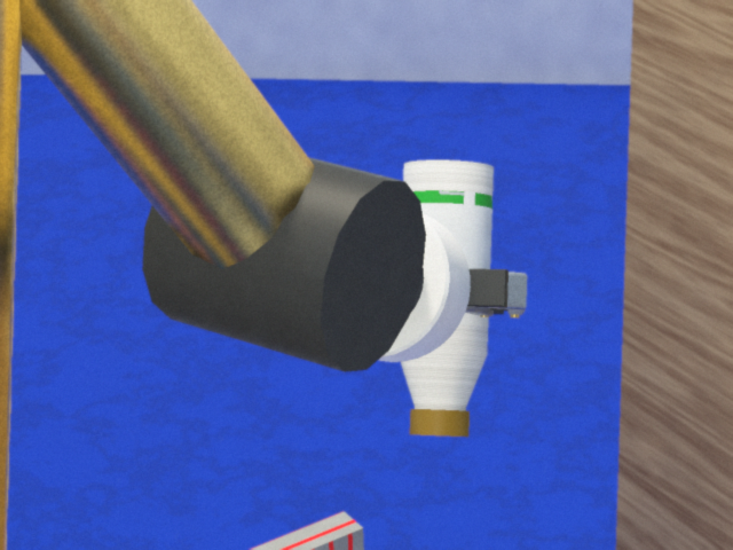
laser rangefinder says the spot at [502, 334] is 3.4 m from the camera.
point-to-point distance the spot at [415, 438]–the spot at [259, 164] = 2.372 m
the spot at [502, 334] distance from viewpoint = 3.4 m
